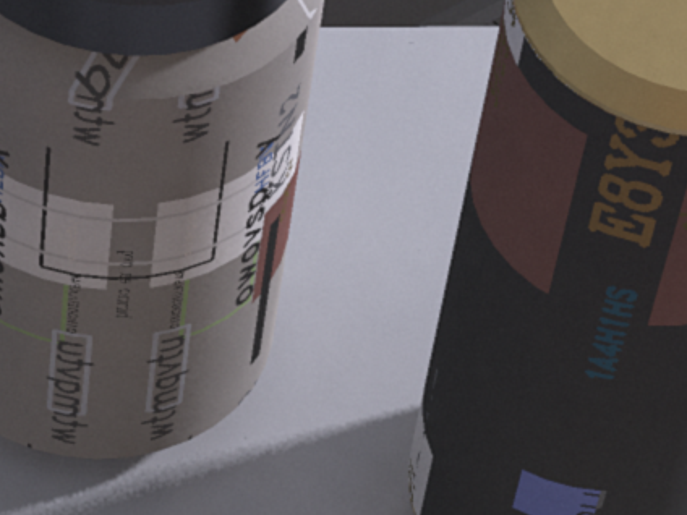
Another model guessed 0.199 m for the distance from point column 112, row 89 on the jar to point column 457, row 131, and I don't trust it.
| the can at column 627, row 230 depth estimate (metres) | 0.514 |
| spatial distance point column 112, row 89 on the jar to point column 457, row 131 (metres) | 0.148 |
